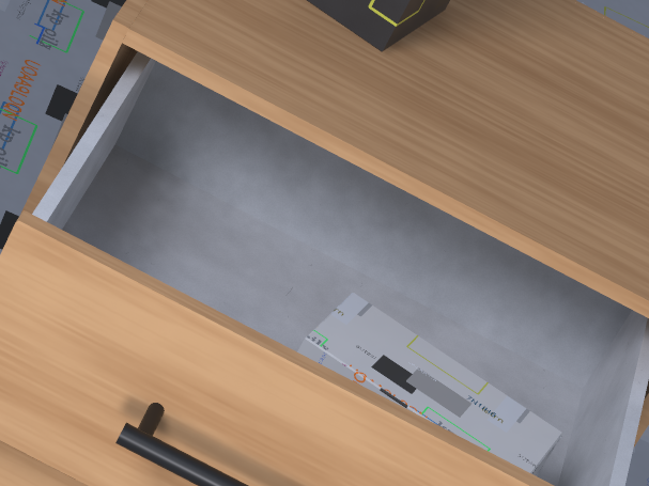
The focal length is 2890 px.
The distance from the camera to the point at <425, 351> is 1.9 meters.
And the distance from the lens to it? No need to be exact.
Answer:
1.9 meters from the camera.
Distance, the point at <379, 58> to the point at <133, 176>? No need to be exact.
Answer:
It comes to 0.2 meters.
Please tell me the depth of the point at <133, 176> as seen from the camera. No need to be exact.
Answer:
Depth: 2.1 meters.
